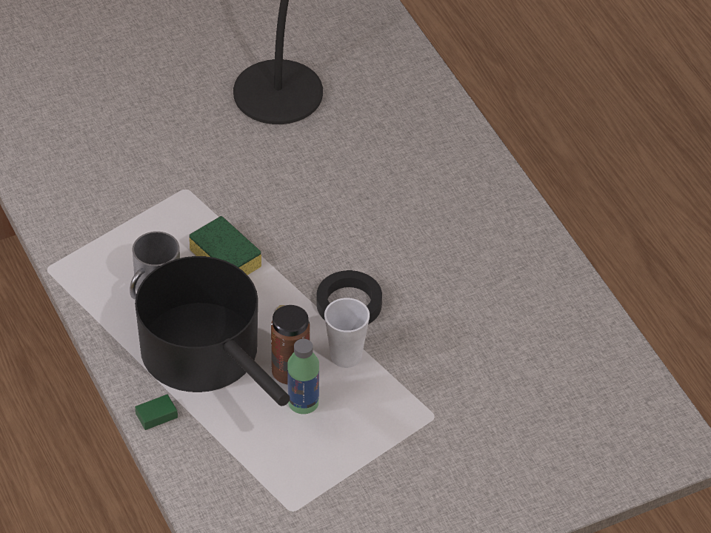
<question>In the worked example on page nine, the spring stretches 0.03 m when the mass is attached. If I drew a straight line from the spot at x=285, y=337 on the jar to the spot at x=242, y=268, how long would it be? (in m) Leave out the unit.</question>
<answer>0.26</answer>
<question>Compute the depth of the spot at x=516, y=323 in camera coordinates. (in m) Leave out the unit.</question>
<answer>4.09</answer>
